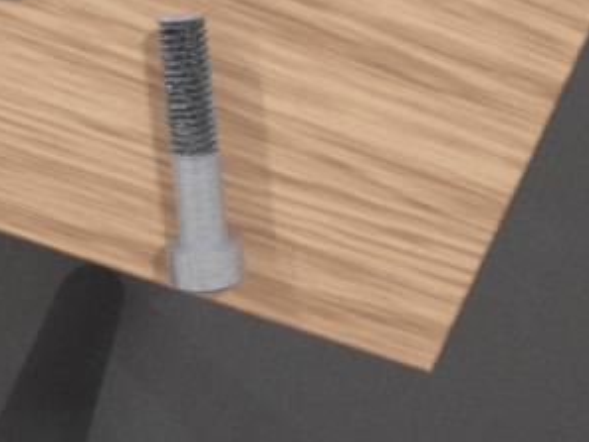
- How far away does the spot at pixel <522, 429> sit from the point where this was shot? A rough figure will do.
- 52 inches
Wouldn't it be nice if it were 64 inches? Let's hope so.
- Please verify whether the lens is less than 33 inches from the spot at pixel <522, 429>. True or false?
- False
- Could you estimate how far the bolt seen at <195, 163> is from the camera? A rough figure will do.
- 11 inches
